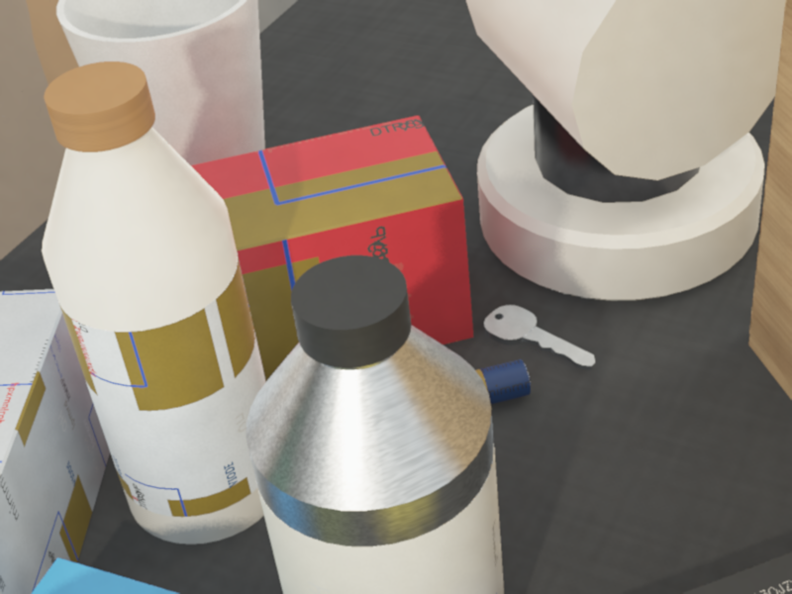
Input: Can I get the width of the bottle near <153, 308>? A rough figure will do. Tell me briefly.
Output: 6 centimeters, roughly.
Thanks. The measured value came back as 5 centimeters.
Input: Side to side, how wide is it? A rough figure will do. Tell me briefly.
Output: 5 centimeters
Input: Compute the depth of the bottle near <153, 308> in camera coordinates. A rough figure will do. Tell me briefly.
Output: 34 centimeters.
